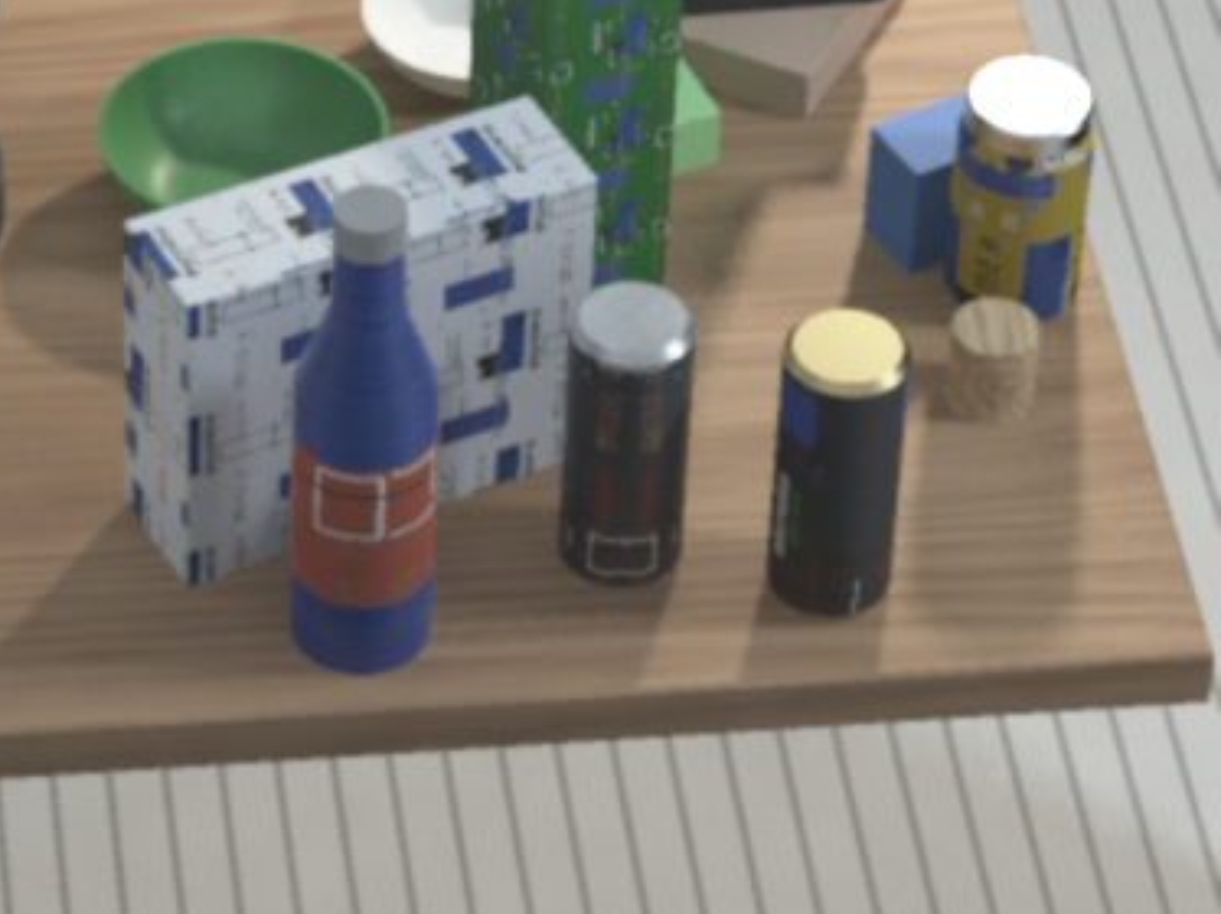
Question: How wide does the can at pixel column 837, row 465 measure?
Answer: about 0.05 m

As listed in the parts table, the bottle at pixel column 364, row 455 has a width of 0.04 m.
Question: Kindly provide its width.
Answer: 0.04 m

